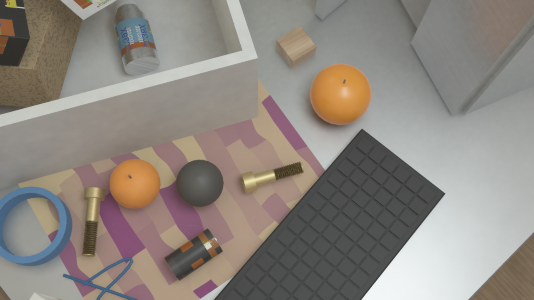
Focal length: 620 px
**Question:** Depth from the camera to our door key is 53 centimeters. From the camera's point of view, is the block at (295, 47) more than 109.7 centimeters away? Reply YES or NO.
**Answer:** NO

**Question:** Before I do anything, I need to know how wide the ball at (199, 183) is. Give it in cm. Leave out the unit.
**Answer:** 5.5

